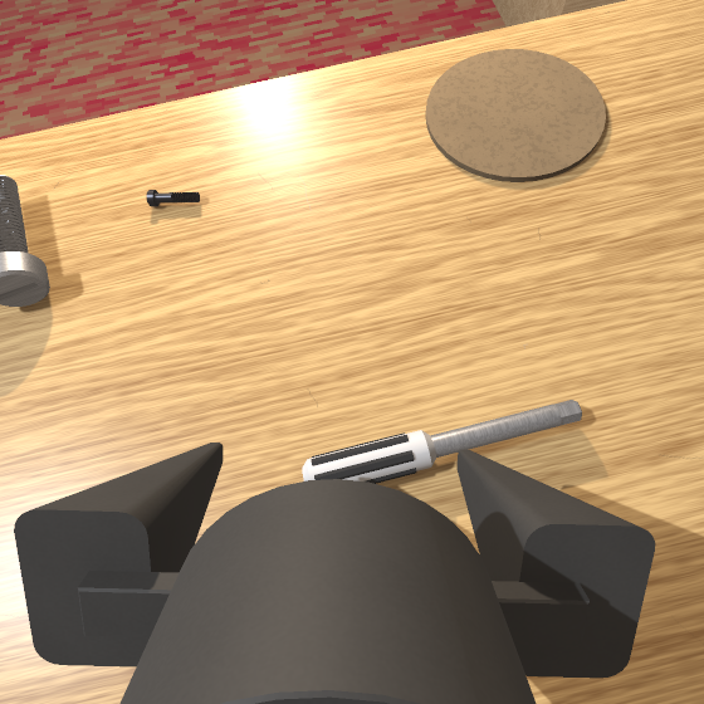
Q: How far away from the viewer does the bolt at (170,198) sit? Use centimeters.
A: 30.4
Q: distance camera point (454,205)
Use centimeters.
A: 29.4
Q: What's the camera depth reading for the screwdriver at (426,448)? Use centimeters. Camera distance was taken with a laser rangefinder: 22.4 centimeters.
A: 22.4
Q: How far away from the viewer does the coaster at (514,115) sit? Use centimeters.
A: 31.3
